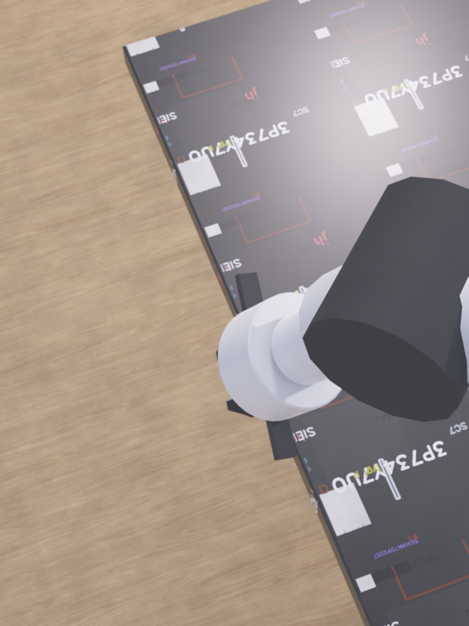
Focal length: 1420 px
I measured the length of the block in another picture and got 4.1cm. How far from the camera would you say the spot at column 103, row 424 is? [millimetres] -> 2018
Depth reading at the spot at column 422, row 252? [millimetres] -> 777
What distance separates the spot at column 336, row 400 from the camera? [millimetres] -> 1148
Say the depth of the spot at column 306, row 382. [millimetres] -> 906
